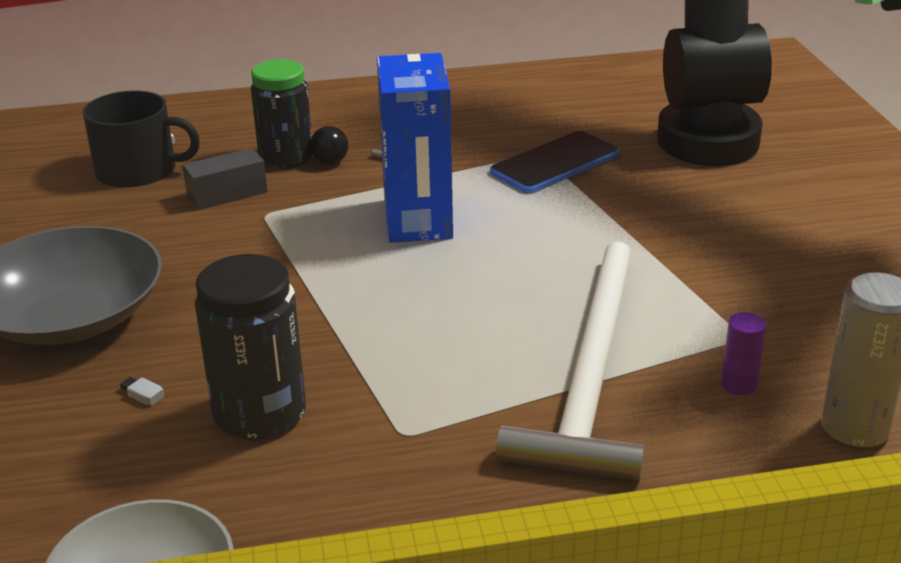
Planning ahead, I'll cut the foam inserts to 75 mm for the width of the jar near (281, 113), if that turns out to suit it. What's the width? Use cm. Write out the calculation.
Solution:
Distance from the camera ≈ 135.6 cm
Opposite edges: (254, 116), (309, 111)
Span in the image = √((309 − 254)² + (116 − 111)²) = 55 px
Focal length ≈ 1240 px
True span = distance from the camera × span in the image / focal length = 135.6 × 55 / 1240 = 6.0 cm
